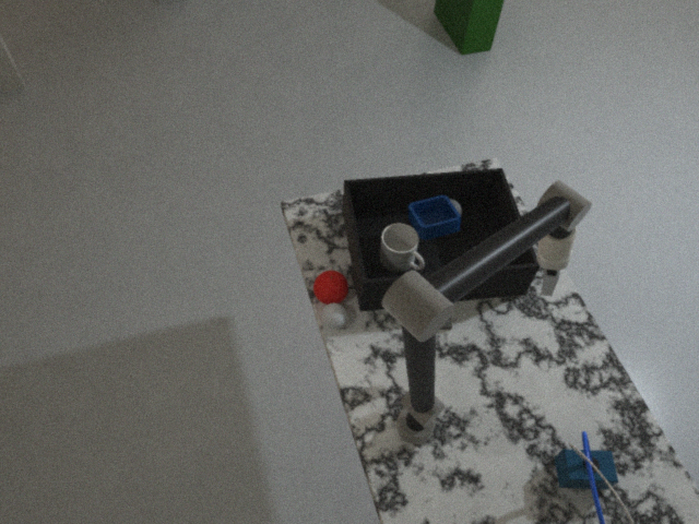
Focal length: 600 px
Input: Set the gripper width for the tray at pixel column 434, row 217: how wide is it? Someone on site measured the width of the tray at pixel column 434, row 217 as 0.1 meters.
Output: 0.1 meters wide.
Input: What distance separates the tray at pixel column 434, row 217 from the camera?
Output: That's 1.28 meters.
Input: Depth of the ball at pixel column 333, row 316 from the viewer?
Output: The camera is 1.16 meters from the ball at pixel column 333, row 316.
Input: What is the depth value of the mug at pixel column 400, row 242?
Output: 1.32 meters from the camera.
